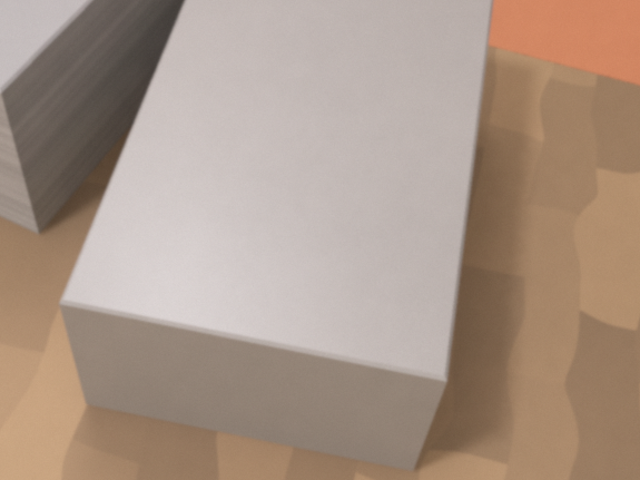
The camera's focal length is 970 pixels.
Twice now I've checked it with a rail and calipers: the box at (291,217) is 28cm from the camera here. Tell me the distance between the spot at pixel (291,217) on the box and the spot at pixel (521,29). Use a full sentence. Measured in 3D, the distance from the spot at pixel (291,217) on the box to the spot at pixel (521,29) is 20cm.
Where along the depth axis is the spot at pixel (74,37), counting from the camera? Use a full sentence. Seen from the camera, the spot at pixel (74,37) lies at a depth of 31cm.
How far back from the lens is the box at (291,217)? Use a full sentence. Along the camera's viewing axis, the box at (291,217) is 28cm out.
